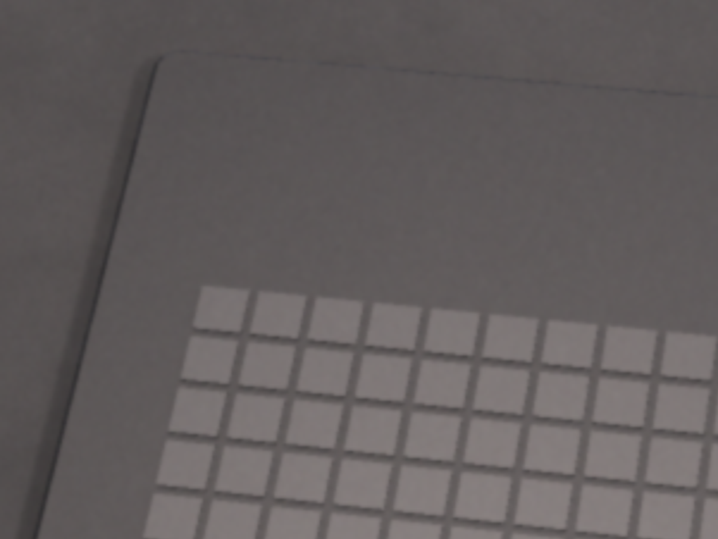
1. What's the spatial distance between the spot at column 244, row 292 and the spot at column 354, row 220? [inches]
1.7 inches
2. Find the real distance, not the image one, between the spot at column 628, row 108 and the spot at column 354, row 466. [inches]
6.2 inches
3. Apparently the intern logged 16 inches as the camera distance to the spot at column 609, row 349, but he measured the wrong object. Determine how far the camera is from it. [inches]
36.7 inches
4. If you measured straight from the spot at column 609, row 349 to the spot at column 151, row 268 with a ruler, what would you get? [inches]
6.1 inches
